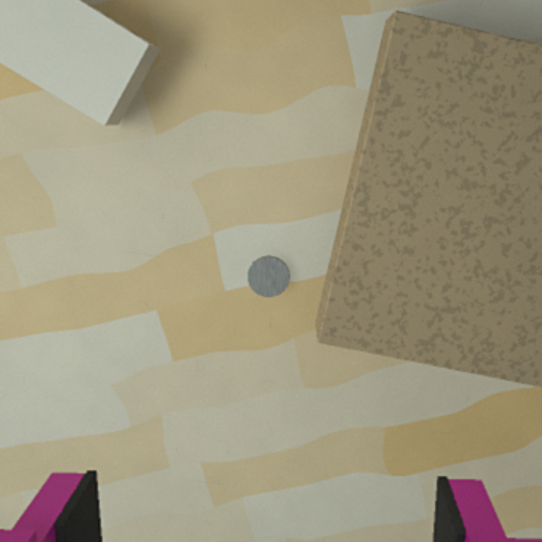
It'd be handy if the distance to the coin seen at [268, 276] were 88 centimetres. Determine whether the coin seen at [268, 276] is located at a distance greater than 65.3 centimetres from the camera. no
